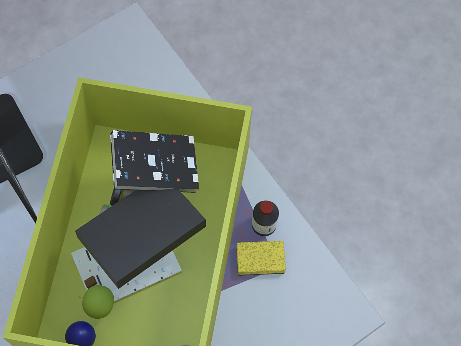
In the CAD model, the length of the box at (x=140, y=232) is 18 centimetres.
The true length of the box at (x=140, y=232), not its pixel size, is 18 centimetres.
